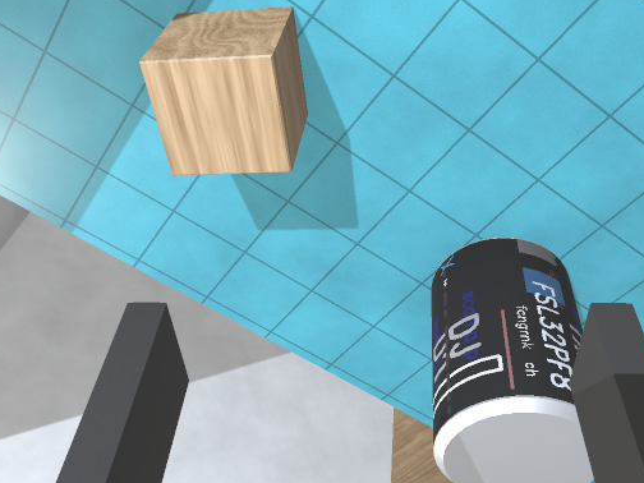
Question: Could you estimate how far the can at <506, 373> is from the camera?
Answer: 27.9 centimetres.

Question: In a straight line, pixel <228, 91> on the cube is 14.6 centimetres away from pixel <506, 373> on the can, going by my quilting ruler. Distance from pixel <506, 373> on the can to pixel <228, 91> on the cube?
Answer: Straight line: 14.6 centimetres.

